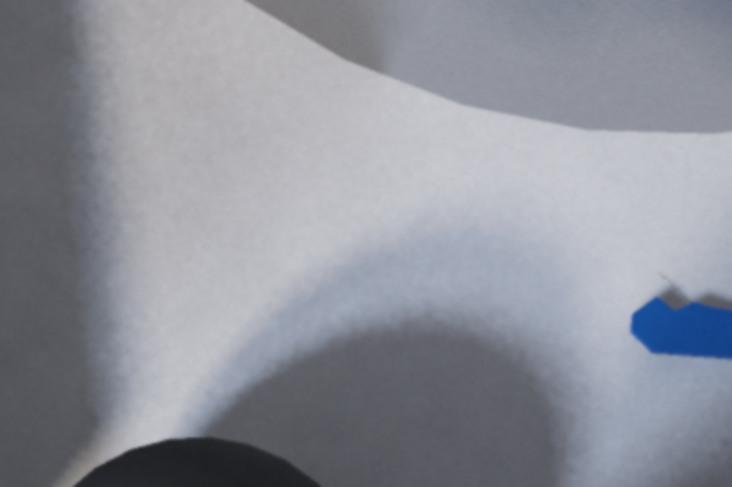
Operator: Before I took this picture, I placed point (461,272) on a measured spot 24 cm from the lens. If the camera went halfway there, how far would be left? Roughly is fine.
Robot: 12 cm
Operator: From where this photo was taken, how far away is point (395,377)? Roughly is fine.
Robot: 24 cm
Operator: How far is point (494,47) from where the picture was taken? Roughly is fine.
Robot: 22 cm
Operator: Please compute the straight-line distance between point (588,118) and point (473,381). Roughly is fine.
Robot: 3 cm
